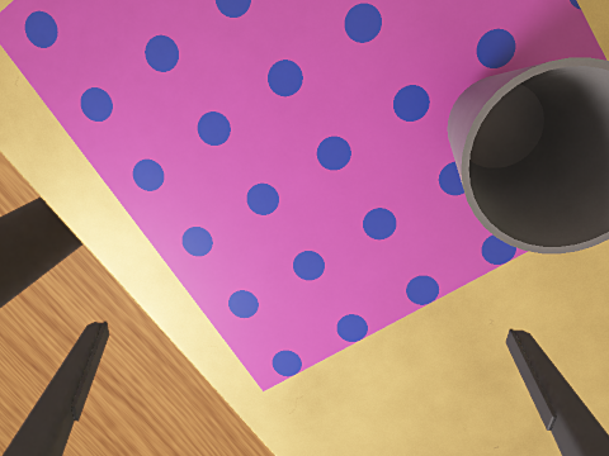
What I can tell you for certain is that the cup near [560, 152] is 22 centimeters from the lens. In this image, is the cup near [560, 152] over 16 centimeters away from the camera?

yes

